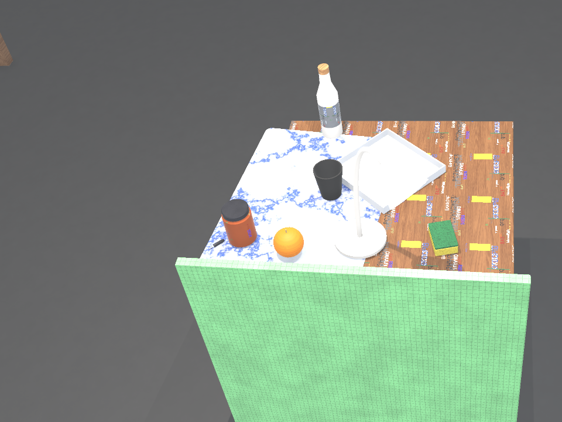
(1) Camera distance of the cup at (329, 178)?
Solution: 2.02 m
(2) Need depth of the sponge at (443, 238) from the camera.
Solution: 1.9 m
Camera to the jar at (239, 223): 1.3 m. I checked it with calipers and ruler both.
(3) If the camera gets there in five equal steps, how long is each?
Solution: 0.26 m
